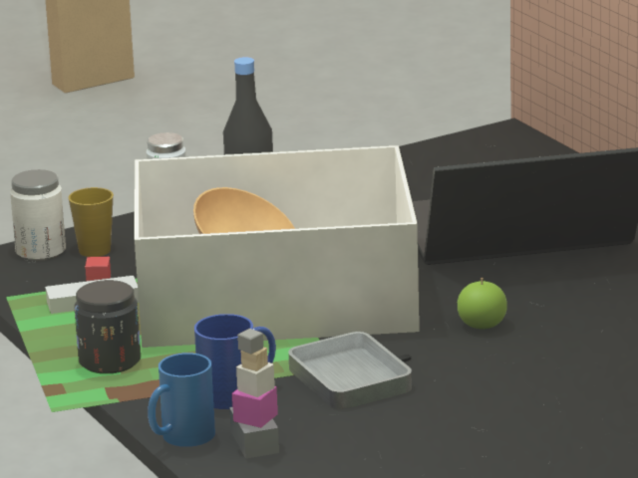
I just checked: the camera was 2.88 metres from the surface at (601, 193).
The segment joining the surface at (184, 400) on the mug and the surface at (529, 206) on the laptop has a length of 0.53 metres.
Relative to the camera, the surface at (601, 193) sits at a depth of 2.88 metres.
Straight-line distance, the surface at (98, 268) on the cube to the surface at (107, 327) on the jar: 0.23 metres.
